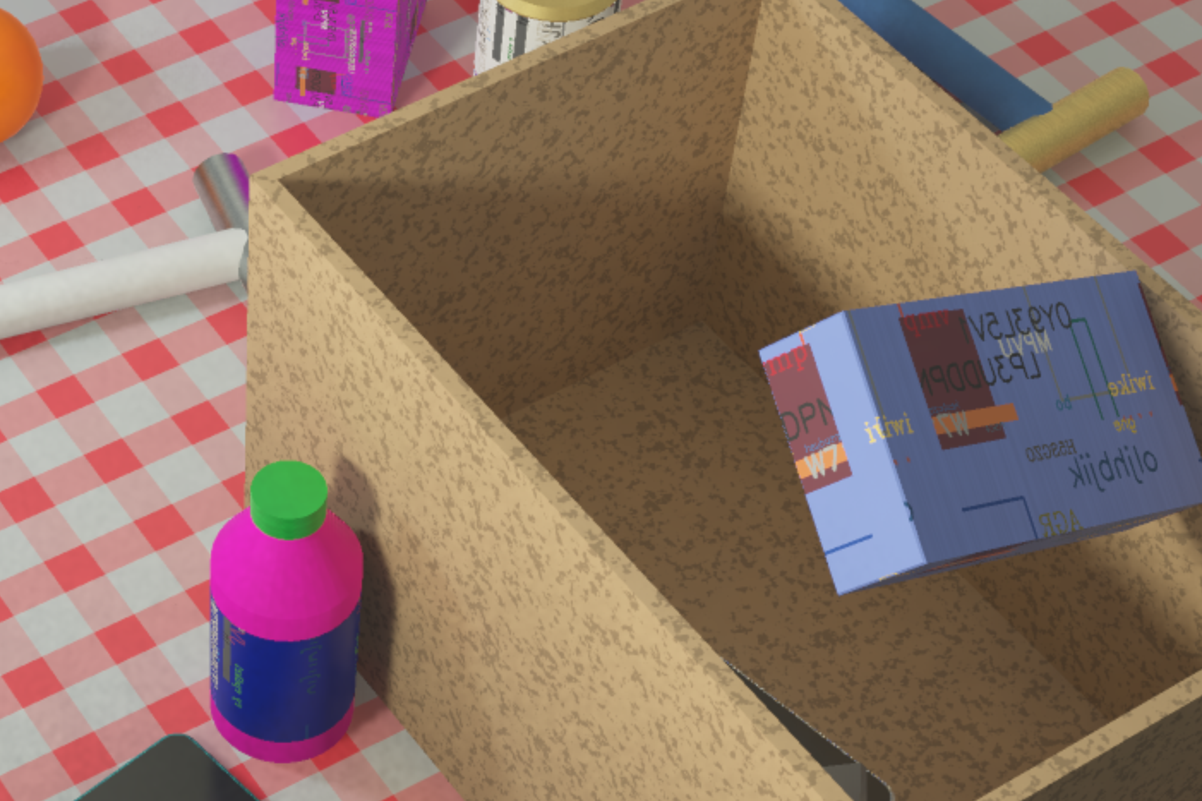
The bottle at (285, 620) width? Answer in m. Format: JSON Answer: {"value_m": 0.06}
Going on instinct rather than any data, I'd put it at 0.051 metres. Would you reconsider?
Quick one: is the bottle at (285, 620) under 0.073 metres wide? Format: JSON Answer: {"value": true}
